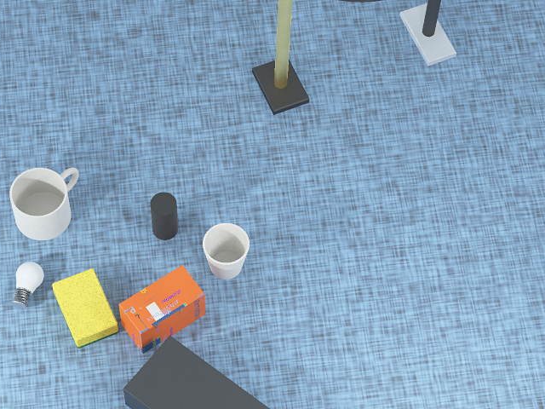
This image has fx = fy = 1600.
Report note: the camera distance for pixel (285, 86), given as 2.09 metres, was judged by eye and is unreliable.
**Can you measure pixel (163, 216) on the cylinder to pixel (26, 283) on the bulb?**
Roughly 0.24 metres

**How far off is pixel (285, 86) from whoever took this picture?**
Roughly 2.71 metres

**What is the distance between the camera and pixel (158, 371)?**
Roughly 2.41 metres

